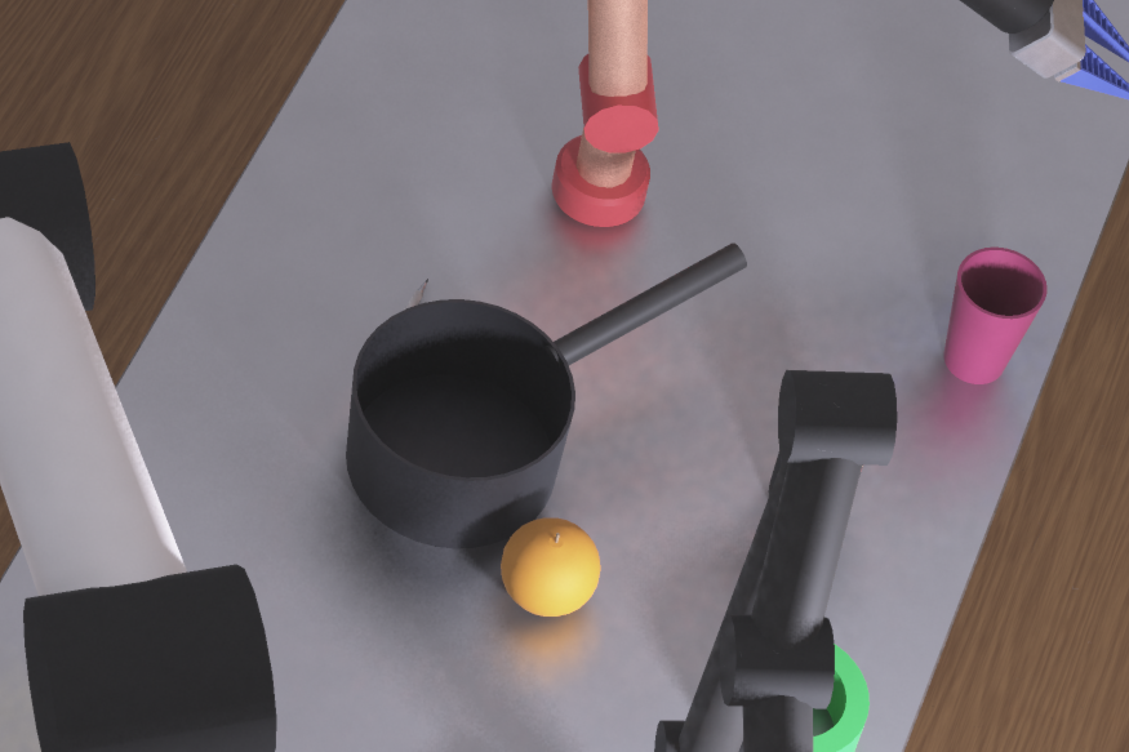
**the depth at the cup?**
2.8 metres

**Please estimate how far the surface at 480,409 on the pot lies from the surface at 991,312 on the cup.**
0.41 metres

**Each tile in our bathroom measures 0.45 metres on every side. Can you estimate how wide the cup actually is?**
0.06 metres

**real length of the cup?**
0.11 metres

